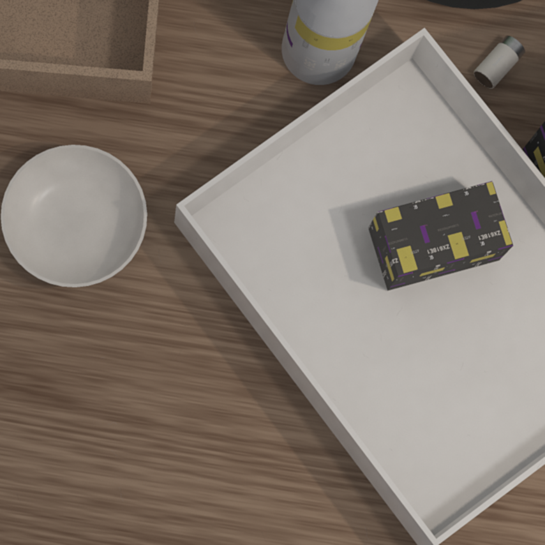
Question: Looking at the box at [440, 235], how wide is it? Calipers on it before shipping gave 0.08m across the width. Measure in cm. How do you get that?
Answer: Actual span = 8.0 cm (given)
Answer: 8.0 cm
